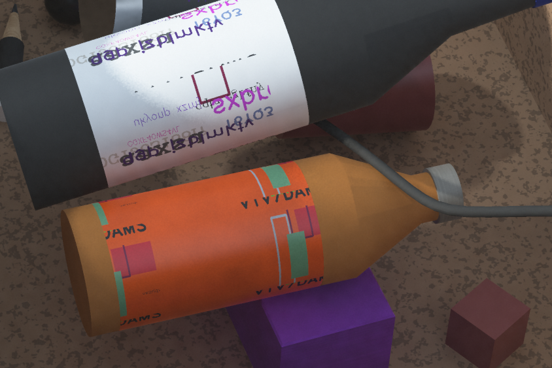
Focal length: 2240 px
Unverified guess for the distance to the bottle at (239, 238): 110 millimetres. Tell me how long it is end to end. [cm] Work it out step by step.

Distance from the camera ≈ 115.7 cm
Edge pixels: (69, 274), (414, 199)
Size in the image = √((414 - 69)² + (274 - 199)²) = 353 px
Real size = distance from the camera × size in the image / focal length = 115.7 × 353 / 2240 = 18.2 cm
